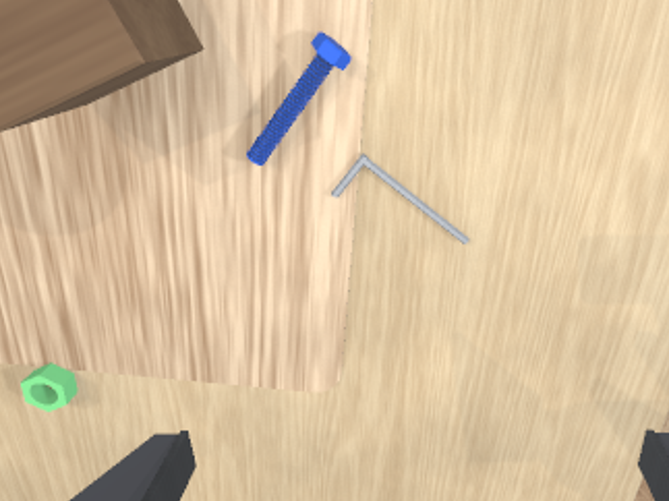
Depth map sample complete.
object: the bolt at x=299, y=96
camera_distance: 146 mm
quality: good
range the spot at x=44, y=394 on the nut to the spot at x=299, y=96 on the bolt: 141 mm.
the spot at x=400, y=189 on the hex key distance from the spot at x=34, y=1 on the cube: 92 mm.
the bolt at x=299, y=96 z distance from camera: 146 mm.
